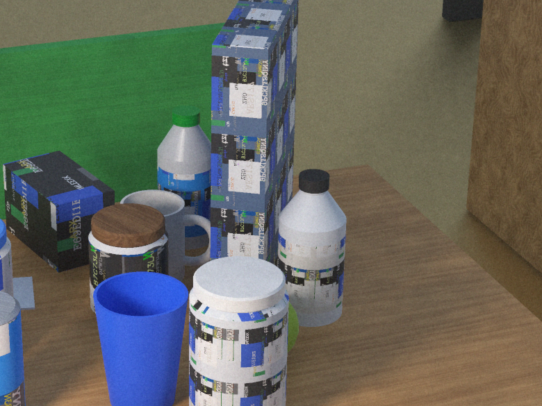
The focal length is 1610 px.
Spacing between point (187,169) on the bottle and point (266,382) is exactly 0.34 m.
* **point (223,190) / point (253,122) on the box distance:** 0.07 m.
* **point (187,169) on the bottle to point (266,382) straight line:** 0.34 m.
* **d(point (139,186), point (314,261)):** 0.57 m.
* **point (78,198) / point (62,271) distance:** 0.07 m.
